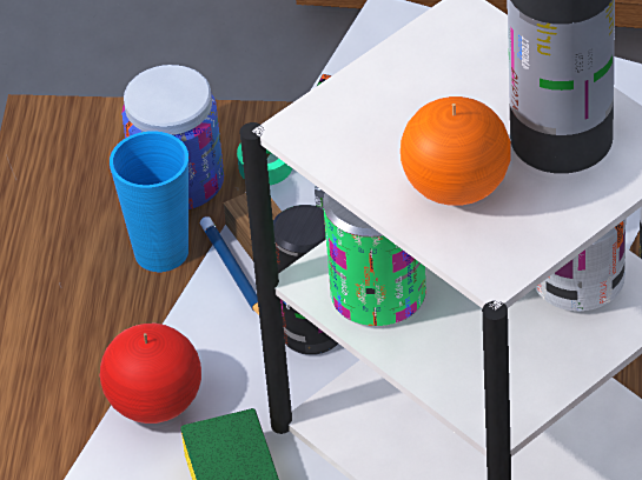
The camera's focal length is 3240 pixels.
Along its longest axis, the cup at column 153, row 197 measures 0.12 m.
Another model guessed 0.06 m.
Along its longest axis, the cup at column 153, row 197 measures 0.12 m.
